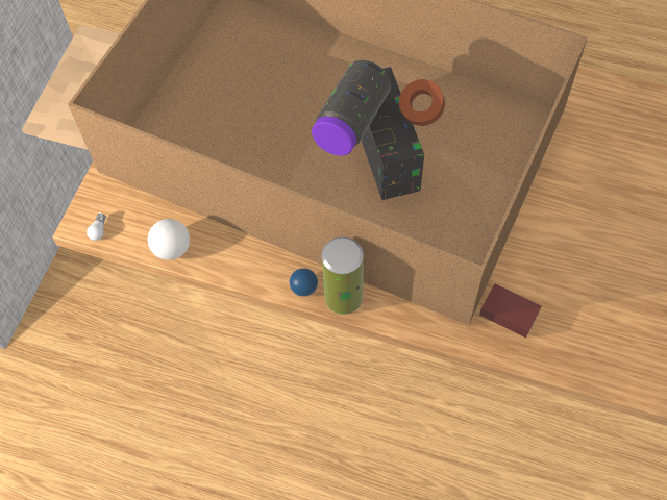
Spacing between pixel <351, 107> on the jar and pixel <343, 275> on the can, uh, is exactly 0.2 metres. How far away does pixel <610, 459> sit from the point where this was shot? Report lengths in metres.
Approximately 1.604 metres.
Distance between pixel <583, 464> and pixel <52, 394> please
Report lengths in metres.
Approximately 0.947 metres.
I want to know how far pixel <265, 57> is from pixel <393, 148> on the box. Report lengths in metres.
Approximately 0.285 metres.
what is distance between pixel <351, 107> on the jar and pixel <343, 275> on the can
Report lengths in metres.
0.2 metres.
